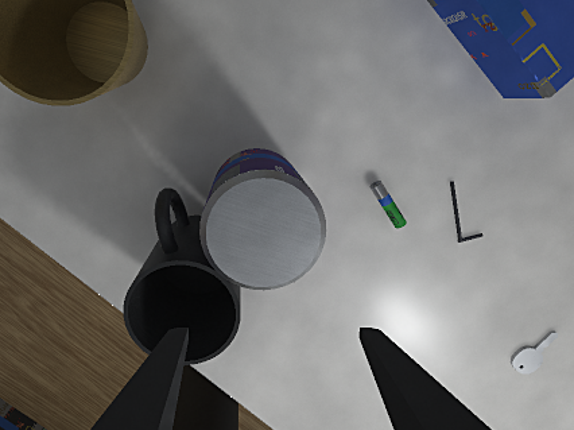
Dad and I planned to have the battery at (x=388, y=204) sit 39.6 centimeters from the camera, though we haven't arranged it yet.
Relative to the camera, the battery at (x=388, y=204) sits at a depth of 33 centimeters.
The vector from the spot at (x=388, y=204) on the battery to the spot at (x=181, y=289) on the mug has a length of 19.4 centimeters.
